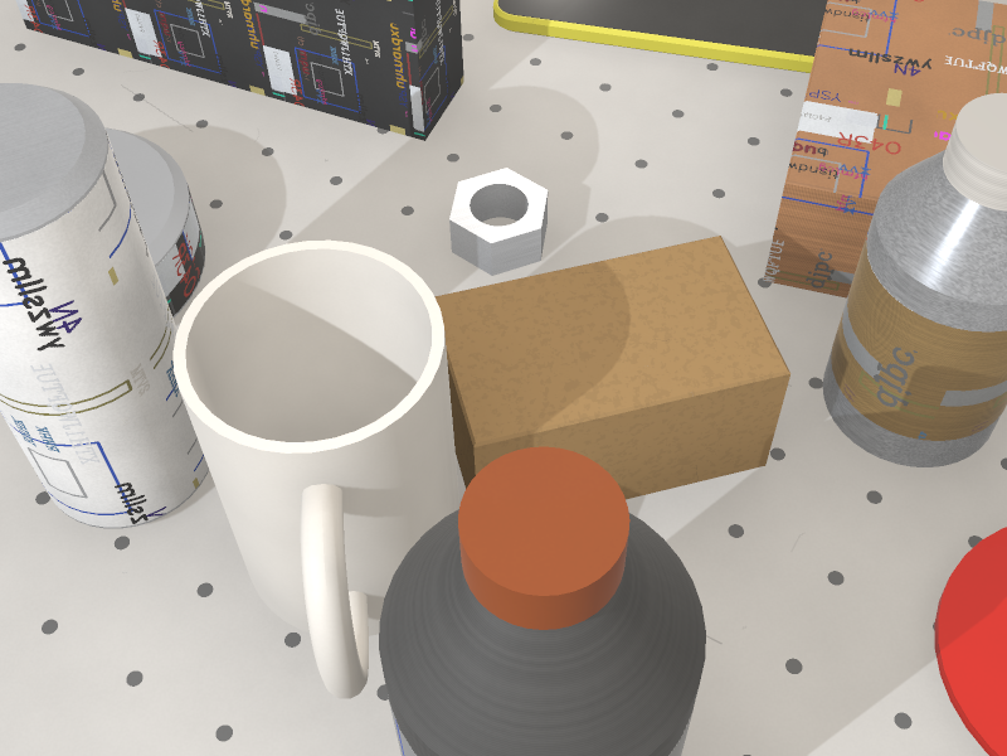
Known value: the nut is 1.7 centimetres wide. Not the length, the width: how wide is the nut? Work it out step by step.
Physical size ≈ 1.7 cm (from the question)
Answer: 1.7 cm
